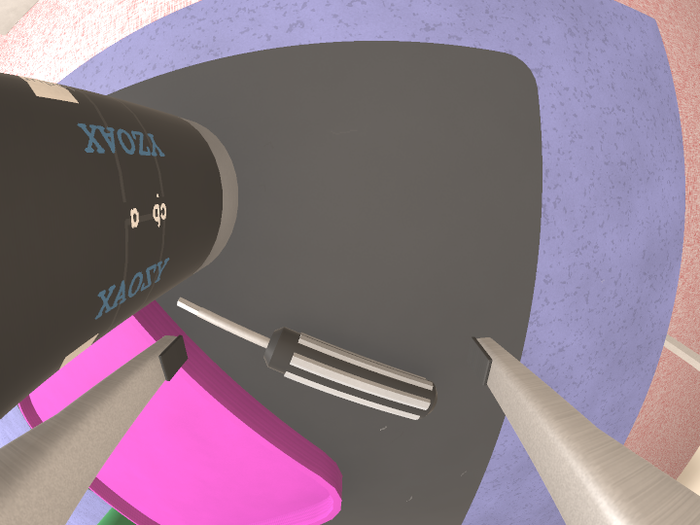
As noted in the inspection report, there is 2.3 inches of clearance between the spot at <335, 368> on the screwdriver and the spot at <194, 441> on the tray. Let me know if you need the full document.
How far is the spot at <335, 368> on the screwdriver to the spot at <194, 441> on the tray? 2.3 inches
